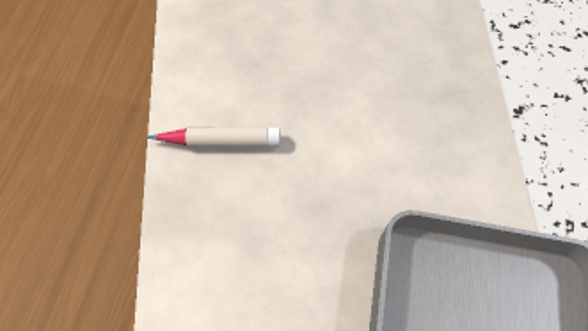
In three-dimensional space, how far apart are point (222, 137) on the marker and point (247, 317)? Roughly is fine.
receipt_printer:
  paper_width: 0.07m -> 0.12m
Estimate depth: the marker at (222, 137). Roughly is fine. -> 0.38m
